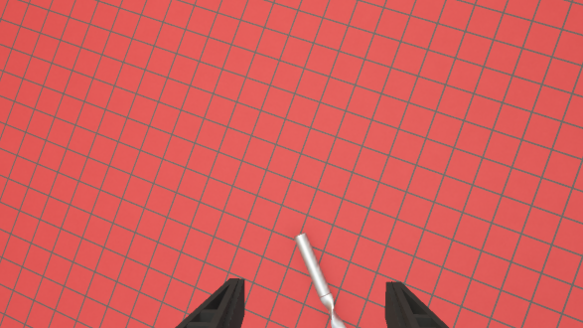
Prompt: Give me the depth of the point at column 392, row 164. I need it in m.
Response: Estimated at 0.323m.

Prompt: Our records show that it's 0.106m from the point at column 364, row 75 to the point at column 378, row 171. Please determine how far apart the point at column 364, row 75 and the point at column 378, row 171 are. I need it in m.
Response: No need to estimate: it's 0.106m.

